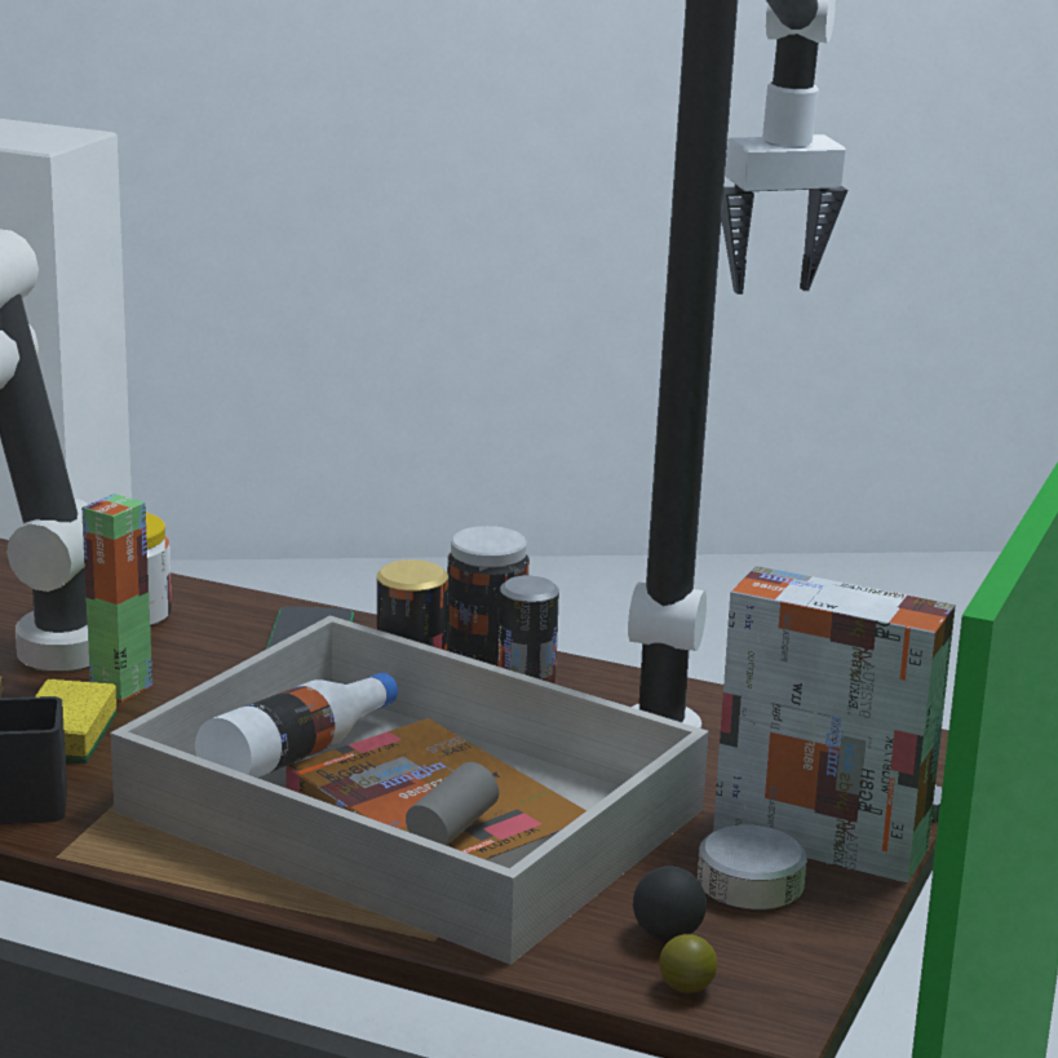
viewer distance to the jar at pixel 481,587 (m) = 2.16
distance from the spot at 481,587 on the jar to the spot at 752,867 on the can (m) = 0.47
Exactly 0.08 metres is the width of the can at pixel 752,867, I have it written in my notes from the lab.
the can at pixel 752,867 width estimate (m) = 0.08
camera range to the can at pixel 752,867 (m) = 1.74
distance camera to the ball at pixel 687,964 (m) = 1.62
